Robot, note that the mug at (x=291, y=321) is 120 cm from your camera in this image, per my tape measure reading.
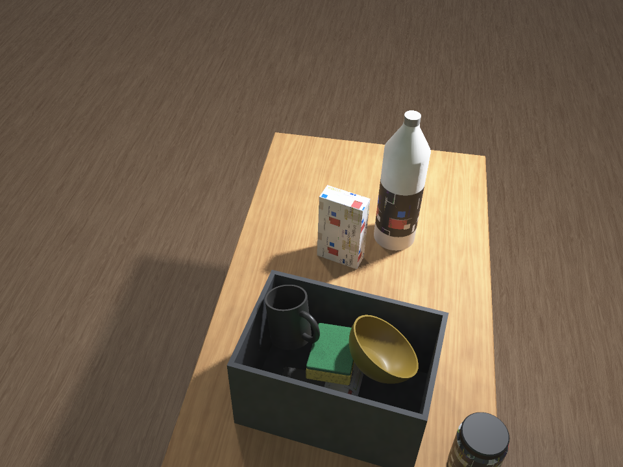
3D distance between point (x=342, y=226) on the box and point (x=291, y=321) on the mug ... 35.8 cm
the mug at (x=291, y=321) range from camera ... 120 cm
